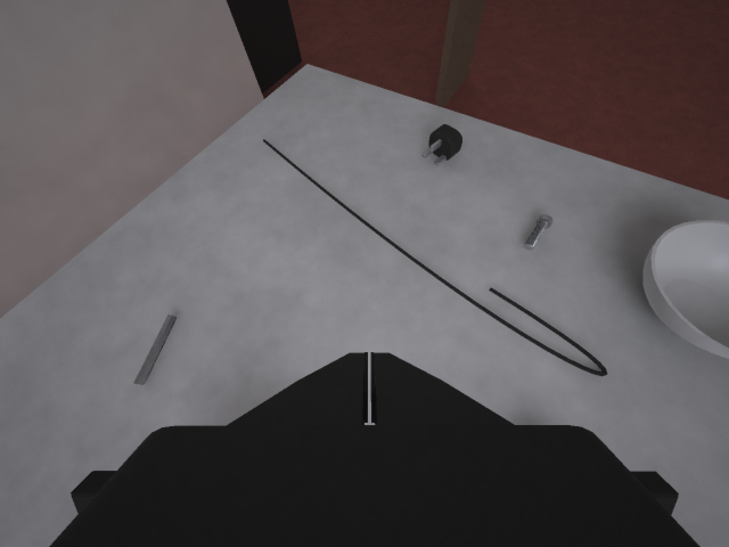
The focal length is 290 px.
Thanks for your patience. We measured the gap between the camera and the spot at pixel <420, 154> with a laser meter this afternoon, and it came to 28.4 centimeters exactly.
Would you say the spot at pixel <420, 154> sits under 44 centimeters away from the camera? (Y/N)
Y
